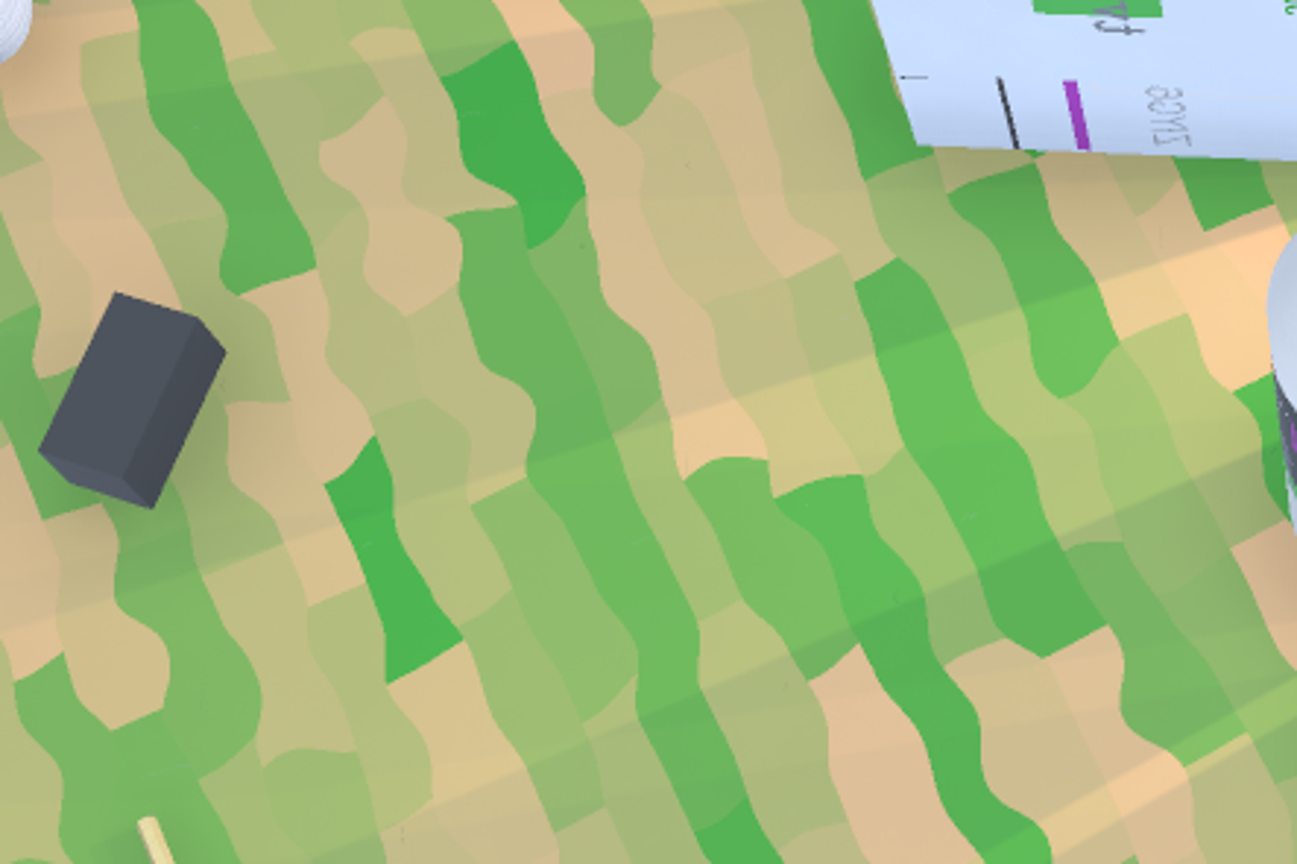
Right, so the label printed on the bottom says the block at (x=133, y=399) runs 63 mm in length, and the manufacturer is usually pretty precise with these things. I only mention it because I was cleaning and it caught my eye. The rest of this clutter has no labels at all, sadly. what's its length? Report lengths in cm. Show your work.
True span = 6.3 cm (your figure)
There's nothing to calculate: the length is 6.3 cm.
